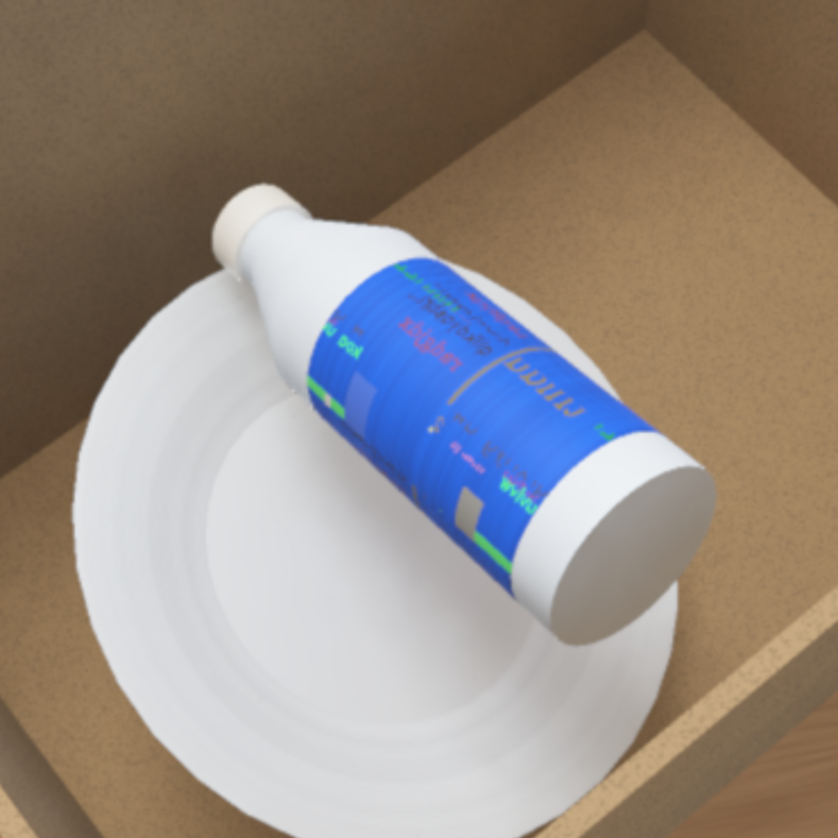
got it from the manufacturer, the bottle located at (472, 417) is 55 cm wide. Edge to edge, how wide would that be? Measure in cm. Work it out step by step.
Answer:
55 cm can't be right, so I'll go by the picture.
Distance from the camera ≈ 41.8 cm
Opposite edges: (379, 470), (518, 321)
Size in the image = sqrt((518 - 379)^2 + (470 - 321)^2) = 204 px
Focal length ≈ 1550 px
Actual size = distance from the camera * size in the image / focal length = 41.8 * 204 / 1550 = 5.5 cm
